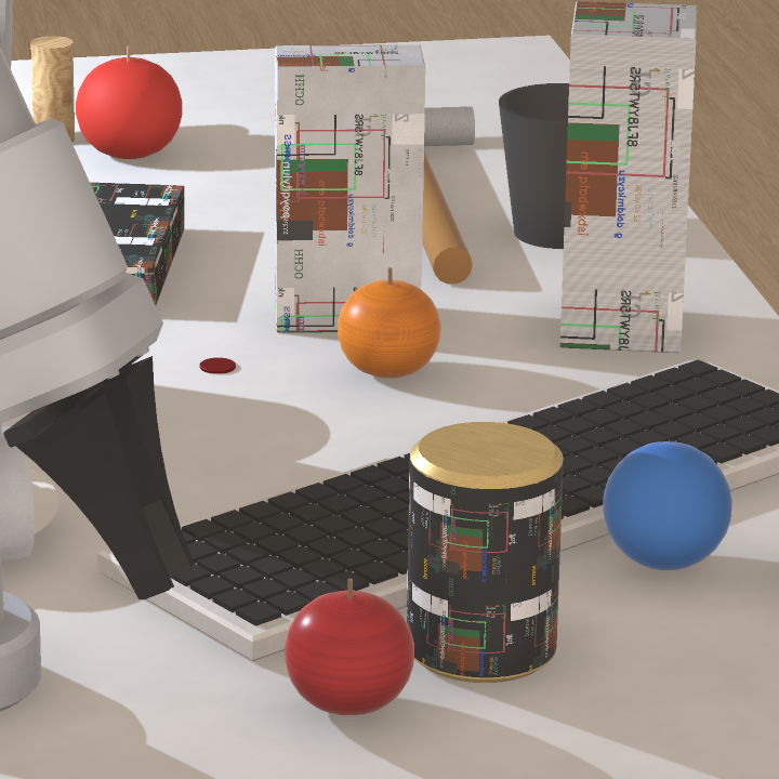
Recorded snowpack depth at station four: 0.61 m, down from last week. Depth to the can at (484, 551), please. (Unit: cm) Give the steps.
Actual size ≈ 7.3 cm
Edges: (407, 550), (559, 553)
Size in the image = √((559 - 407)² + (553 - 550)²) = 152 px
Focal length ≈ 3520 px
Distance from the camera = focal length · actual size / size in the image = 3520 · 7.3 / 152 = 169.1 cm
